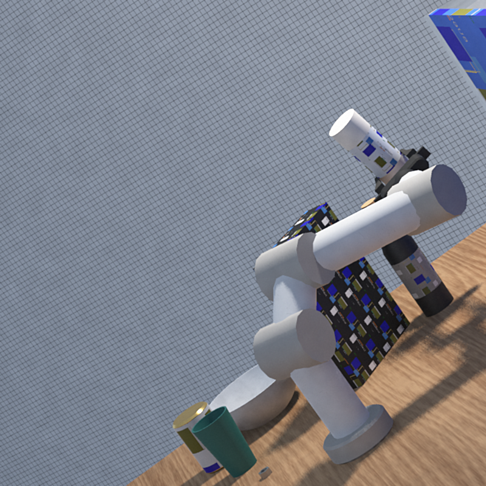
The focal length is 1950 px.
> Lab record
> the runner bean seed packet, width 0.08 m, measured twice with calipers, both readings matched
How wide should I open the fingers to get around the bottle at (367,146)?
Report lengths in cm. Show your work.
Distance from the camera ~ 335.0 cm
Edges: (356, 158), (378, 133)
Size in the image = sqrt((378 - 356)**2 + (158 - 133)**2) = 33 px
Real size = distance from the camera * size in the image / focal length = 335.0 * 33 / 1950 = 5.7 cm
